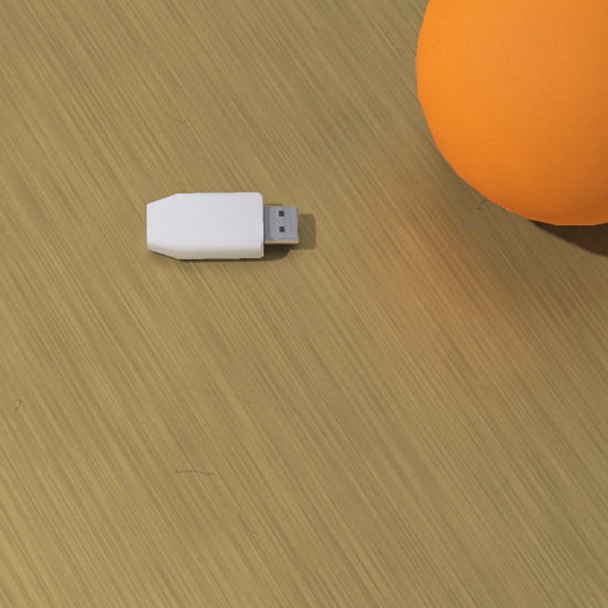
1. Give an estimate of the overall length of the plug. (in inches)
1.2 inches
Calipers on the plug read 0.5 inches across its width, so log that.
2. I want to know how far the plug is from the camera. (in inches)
17.4 inches
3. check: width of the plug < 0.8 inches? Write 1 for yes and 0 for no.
1
